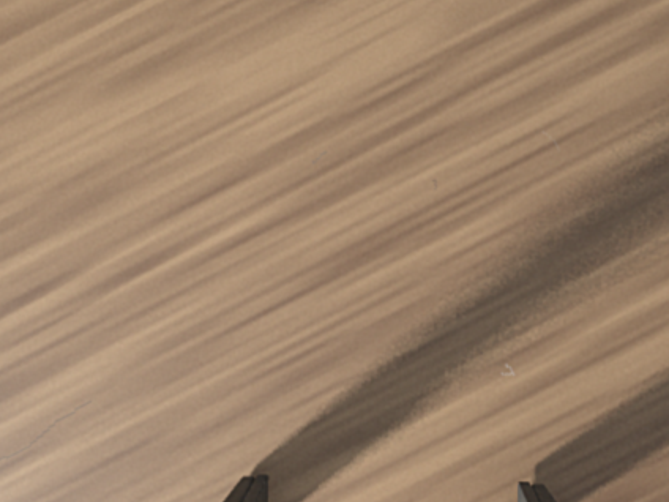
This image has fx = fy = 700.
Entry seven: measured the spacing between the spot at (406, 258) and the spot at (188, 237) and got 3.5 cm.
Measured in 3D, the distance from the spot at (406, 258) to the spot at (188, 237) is 3.5 cm.
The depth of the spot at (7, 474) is 11.9 cm.
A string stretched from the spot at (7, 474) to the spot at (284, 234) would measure 5.9 cm.
